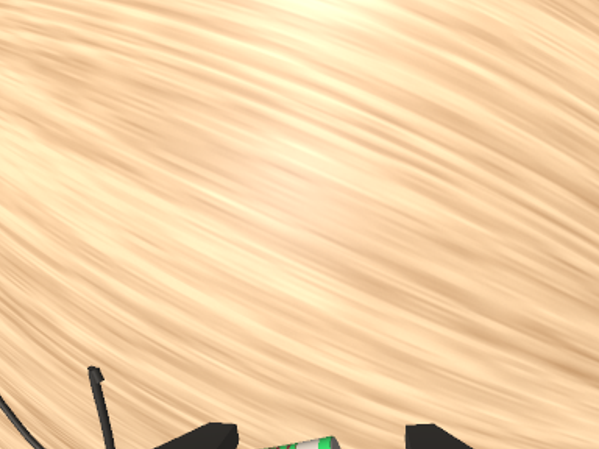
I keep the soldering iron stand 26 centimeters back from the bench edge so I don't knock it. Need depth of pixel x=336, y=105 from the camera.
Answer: 12.1 centimeters.
